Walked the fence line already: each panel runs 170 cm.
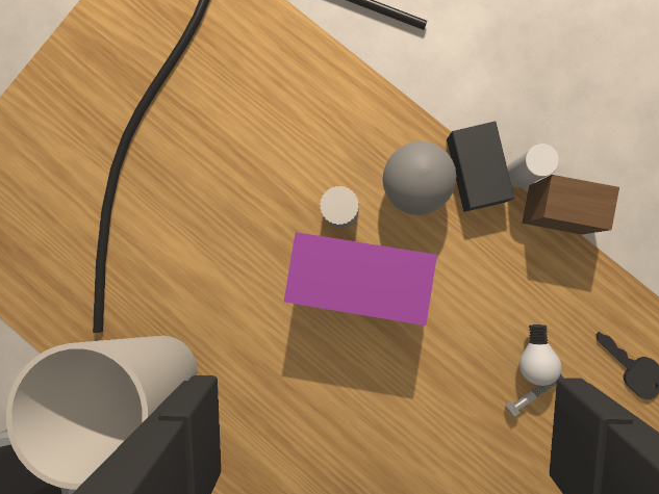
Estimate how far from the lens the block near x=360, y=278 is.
26.1 cm
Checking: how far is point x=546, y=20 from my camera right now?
30.9 cm
